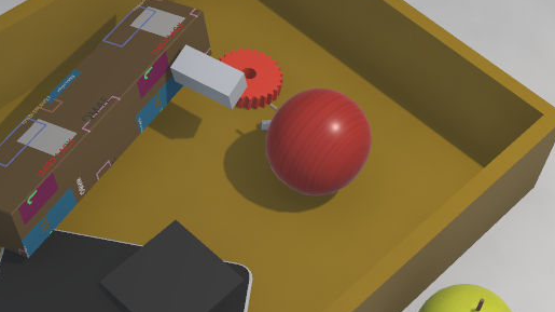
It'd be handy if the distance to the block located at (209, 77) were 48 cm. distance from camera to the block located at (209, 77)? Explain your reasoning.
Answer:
Physical span ~ 4.8 cm
Edges: (176, 60), (242, 93)
Span in pixels = sqrt((242 - 176)**2 + (93 - 60)**2) = 74 px
Focal length ~ 1320 px
Depth = focal length * physical span / span in pixels = 1320 * 4.8 / 74 = 85.6 cm
